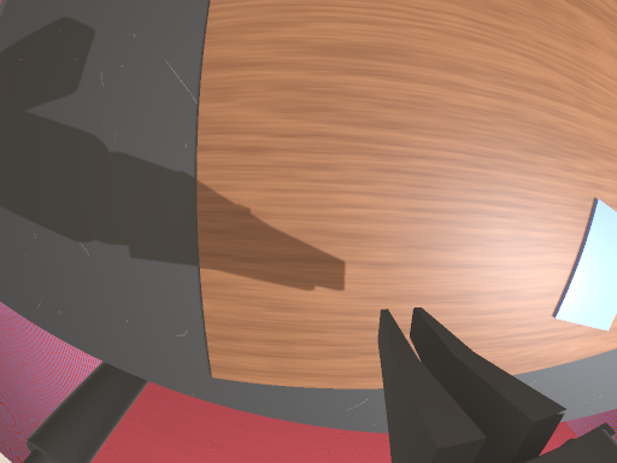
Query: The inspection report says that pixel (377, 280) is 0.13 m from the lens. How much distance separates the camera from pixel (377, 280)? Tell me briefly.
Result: 0.13 m, going by the figure you gave.
